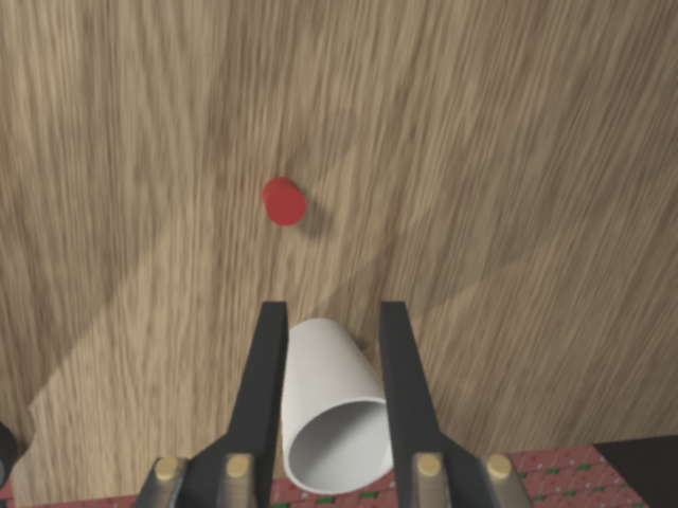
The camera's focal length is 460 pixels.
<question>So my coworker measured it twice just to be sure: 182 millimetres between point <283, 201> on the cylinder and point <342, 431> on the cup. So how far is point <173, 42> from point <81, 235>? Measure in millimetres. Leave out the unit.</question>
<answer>136</answer>
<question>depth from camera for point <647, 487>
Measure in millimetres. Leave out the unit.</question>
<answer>1530</answer>
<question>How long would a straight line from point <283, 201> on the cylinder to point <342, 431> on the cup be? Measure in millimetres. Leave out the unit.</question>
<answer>182</answer>
